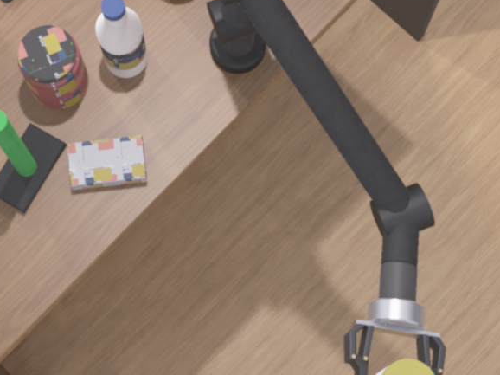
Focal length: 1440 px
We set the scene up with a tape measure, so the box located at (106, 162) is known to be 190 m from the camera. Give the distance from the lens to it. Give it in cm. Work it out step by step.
190 m can't be right, so I'll go by the picture.
True span ≈ 6.2 cm
Edge pixels: (104, 140), (109, 185)
Apparent span = √((109 − 104)² + (185 − 140)²) = 45 px
Depth = focal length × true span / apparent span = 1440 × 6.2 / 45 = 198.4 cm
